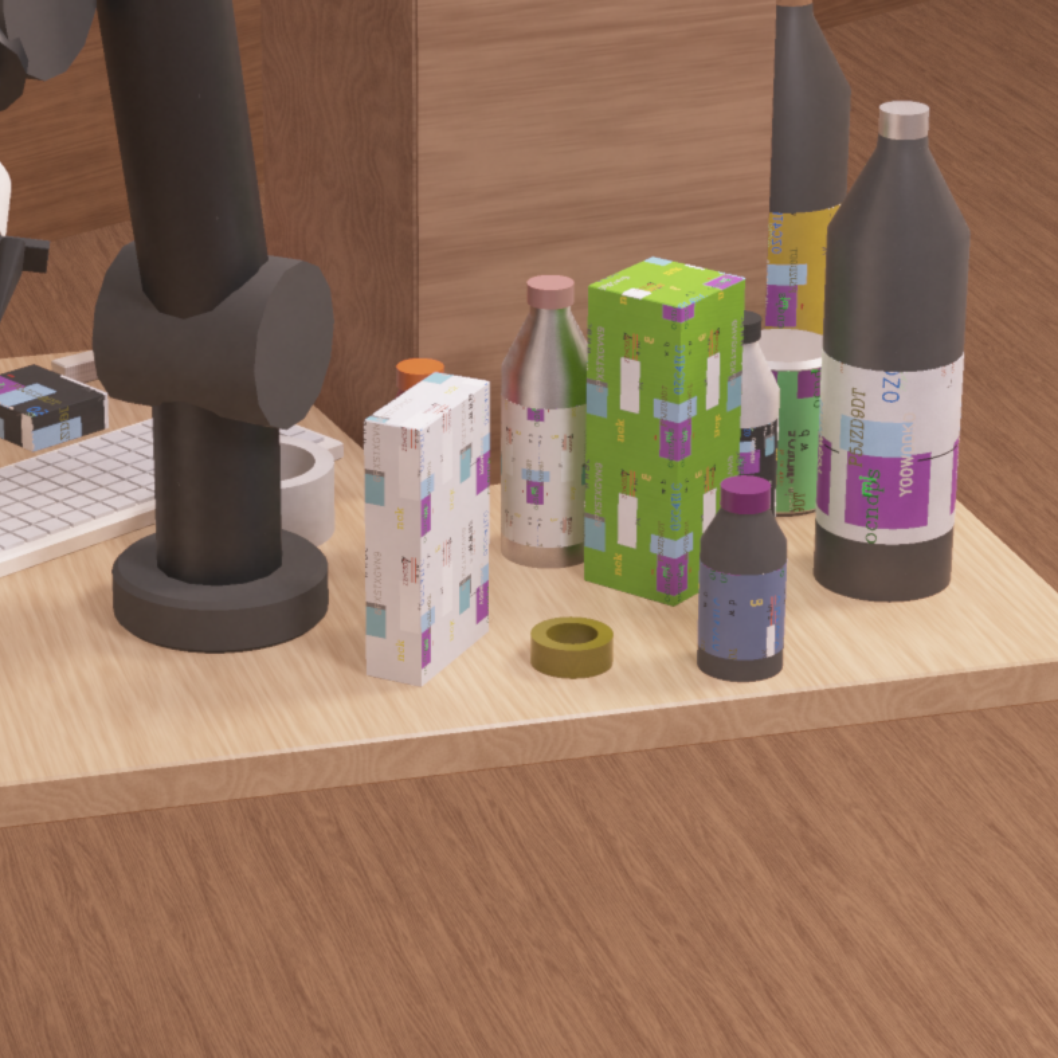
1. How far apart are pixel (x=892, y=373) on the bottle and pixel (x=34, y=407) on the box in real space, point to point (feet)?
It comes to 2.1 feet.
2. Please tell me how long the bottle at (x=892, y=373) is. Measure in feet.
around 1 foot
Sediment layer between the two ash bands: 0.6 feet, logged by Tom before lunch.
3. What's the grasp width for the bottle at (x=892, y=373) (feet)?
Something like 0.3 feet.
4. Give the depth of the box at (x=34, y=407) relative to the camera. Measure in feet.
It's 8.6 feet away.
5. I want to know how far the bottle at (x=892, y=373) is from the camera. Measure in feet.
Around 7.5 feet.
